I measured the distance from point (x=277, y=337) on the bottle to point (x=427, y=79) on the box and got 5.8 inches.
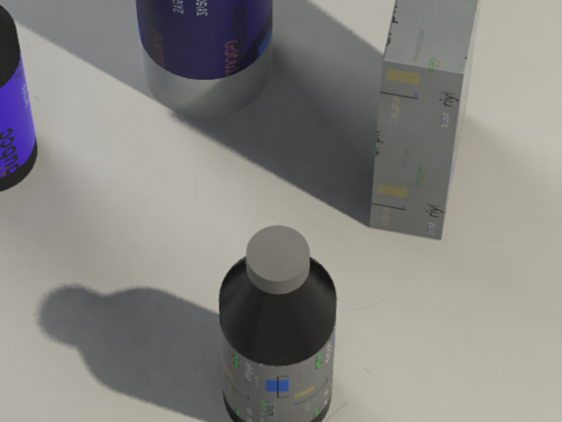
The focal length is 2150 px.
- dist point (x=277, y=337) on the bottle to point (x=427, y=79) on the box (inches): 5.8
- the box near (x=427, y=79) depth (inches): 41.7
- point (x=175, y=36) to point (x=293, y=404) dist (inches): 8.5
